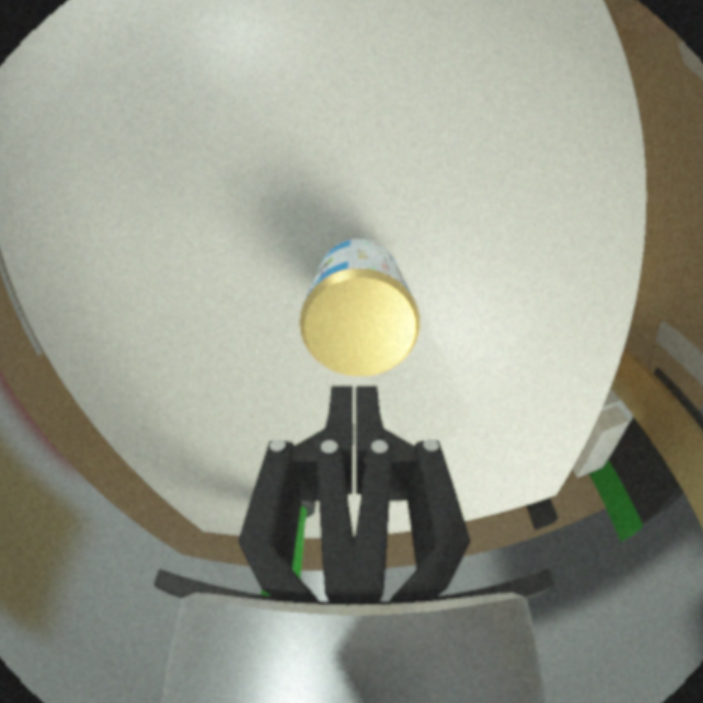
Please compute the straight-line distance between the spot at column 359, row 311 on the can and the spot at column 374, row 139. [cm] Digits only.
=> 16
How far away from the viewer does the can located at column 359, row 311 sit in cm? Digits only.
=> 16
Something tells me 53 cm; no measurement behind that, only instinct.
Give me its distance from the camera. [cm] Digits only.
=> 16
